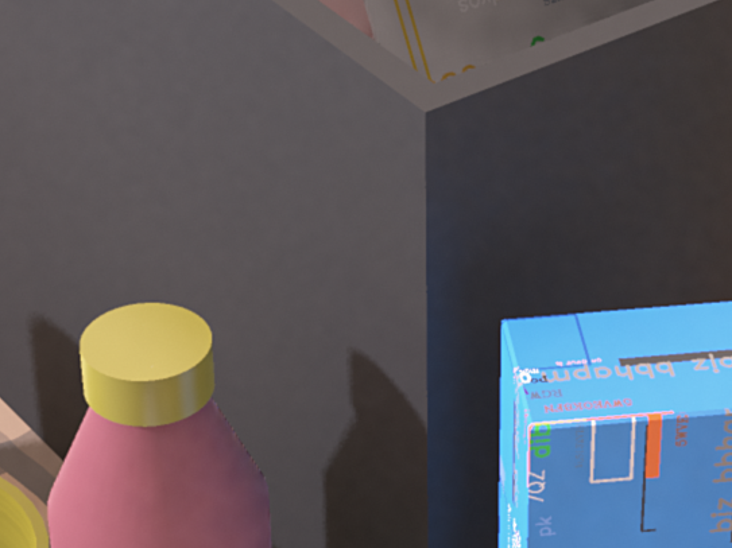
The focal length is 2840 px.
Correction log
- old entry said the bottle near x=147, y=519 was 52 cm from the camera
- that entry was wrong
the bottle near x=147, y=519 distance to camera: 66 cm
